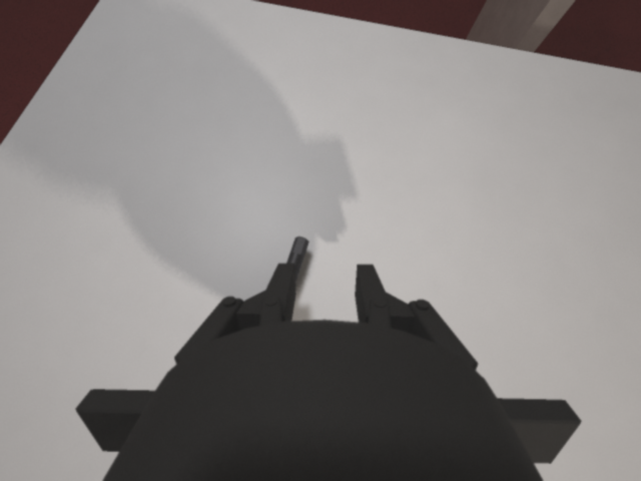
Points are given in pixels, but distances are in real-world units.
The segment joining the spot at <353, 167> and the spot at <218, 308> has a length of 0.126 m.
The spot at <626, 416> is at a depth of 0.144 m.
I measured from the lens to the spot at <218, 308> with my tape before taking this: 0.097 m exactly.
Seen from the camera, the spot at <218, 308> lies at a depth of 0.097 m.
